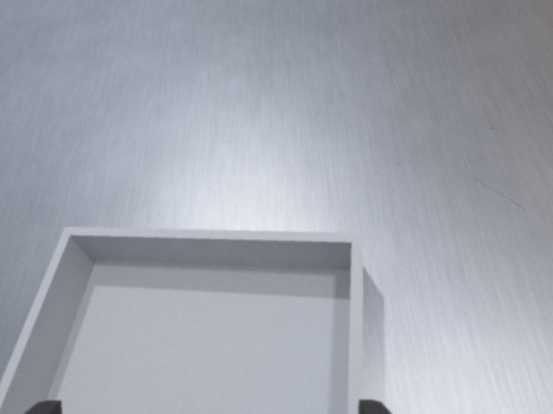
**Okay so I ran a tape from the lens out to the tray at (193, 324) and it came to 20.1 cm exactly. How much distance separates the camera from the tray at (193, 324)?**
20.1 cm.

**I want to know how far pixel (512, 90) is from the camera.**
~25.2 cm.

